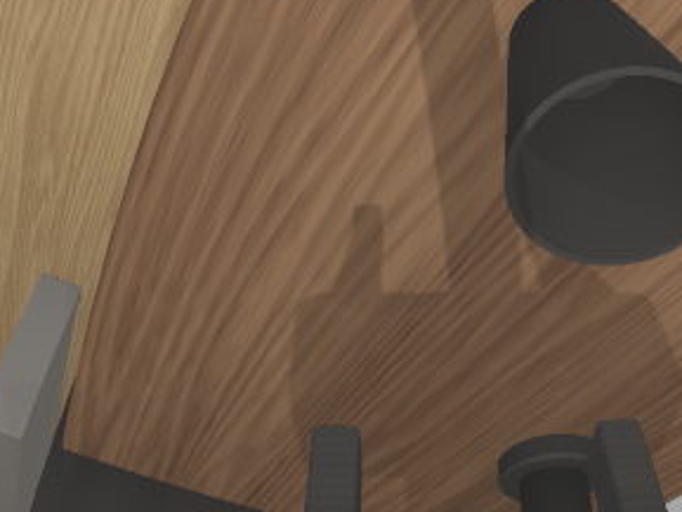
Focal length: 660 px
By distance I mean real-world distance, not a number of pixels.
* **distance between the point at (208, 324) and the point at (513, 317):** 19.1 cm
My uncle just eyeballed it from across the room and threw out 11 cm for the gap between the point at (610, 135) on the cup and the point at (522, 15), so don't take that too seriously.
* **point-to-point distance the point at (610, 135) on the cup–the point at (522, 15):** 6.2 cm
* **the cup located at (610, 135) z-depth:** 26 cm
